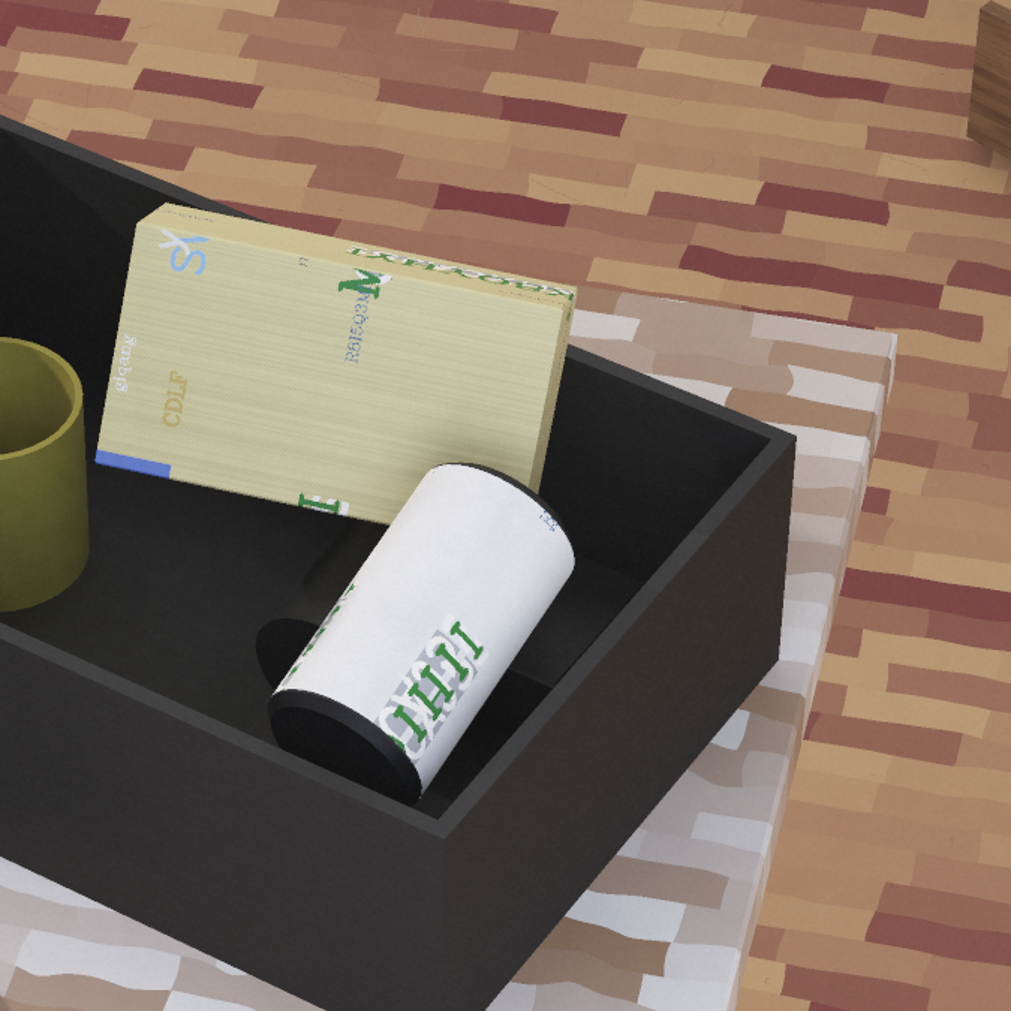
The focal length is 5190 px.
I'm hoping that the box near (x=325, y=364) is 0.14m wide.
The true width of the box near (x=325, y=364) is 0.1m.
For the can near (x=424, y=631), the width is 0.07m.
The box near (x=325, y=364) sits 1.98m from the camera.
